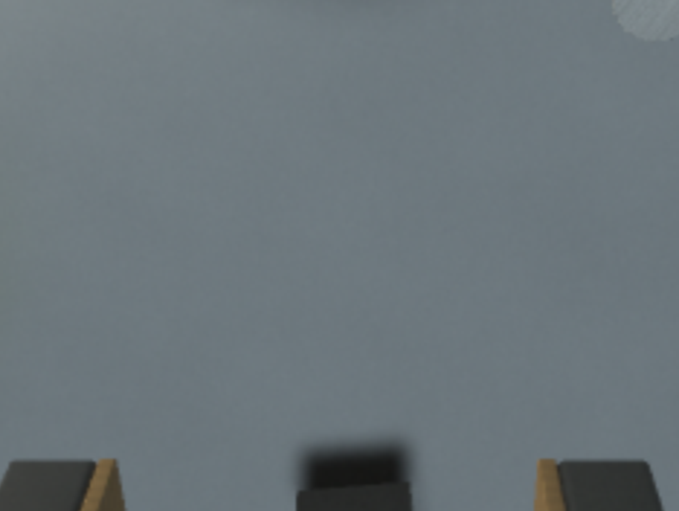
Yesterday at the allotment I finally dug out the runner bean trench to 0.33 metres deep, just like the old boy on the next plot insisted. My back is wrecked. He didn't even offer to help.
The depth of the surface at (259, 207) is 0.26 metres.
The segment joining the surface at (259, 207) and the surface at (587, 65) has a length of 0.09 metres.
